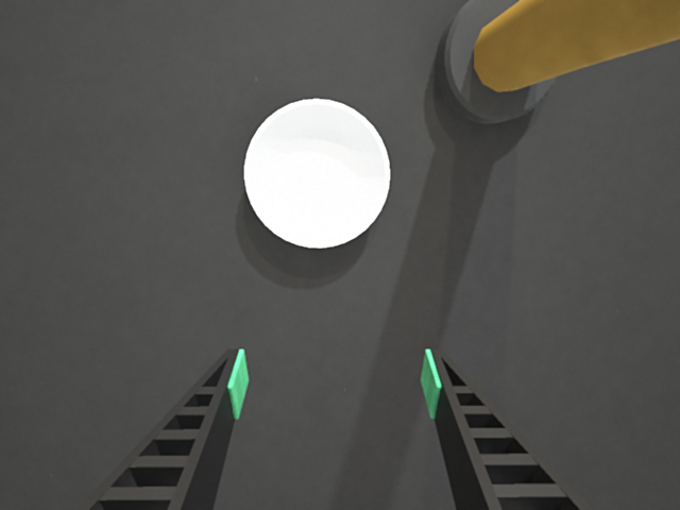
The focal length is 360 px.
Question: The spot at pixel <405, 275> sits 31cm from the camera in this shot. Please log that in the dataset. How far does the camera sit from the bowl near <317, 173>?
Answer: 27.8cm

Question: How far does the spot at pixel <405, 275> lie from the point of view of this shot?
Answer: 31cm

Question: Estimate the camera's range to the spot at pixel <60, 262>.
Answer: 27.6cm

